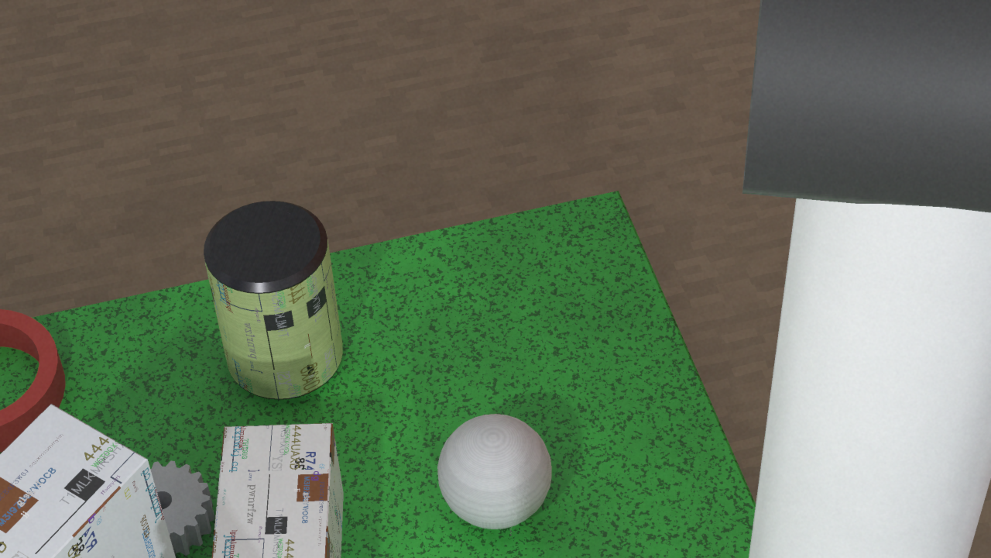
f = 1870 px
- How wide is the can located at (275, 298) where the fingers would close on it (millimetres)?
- My estimate is 72 mm.
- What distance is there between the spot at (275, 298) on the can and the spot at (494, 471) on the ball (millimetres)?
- I get 166 mm.
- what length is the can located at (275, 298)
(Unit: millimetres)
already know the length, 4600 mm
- That 4600 mm doesn't fit this picture. I'd estimate 125 mm.
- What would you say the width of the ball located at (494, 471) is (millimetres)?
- About 65 mm across.
